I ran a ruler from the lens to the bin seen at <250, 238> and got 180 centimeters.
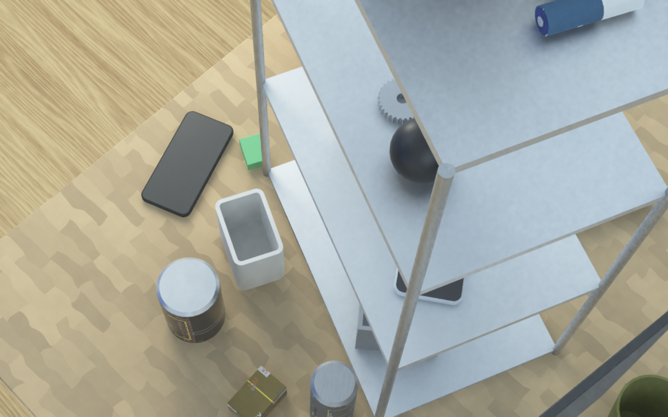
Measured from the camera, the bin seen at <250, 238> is 180 centimeters away.
